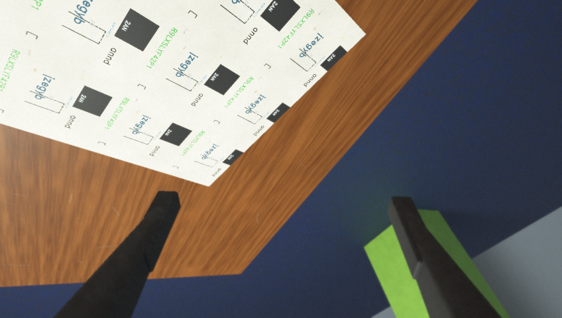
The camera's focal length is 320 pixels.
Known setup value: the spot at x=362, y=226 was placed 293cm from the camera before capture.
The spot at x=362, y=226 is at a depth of 293cm.
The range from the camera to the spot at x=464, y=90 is 185cm.
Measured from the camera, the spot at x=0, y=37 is 21cm away.
